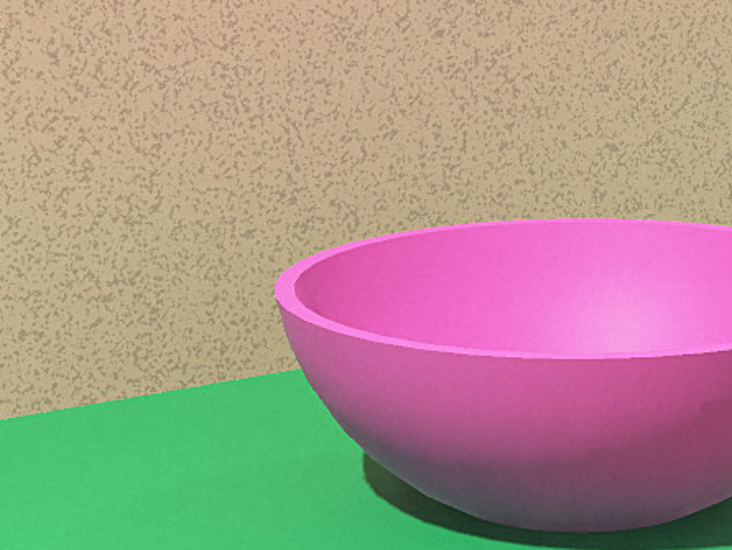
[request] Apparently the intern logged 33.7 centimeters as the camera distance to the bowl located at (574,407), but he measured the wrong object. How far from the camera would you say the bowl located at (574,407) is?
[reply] 36.1 centimeters
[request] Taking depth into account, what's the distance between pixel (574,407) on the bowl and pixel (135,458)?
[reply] 9.7 centimeters
